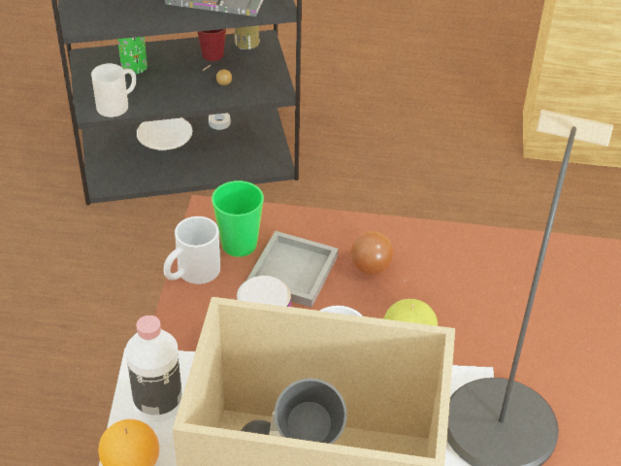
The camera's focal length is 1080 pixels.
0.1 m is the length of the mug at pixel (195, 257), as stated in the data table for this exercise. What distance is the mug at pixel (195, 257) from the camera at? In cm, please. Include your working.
Physical span = 10.0 cm (from the question)
Opposite edges: (192, 216), (192, 282)
Apparent span = 282 - 216 = 66 px
Distance = focal length × physical span / apparent span = 1080 × 10.0 / 66 = 163.6 cm
